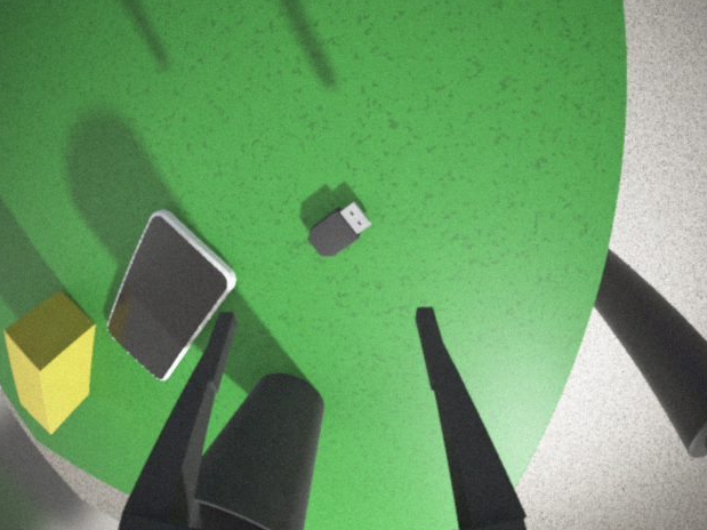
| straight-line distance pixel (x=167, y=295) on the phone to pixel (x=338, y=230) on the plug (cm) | 13 |
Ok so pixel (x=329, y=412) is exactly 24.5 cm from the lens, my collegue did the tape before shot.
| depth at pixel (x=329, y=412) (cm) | 24.5 |
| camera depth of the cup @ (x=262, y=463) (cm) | 16 |
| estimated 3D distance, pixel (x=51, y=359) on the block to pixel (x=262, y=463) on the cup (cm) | 20.5 |
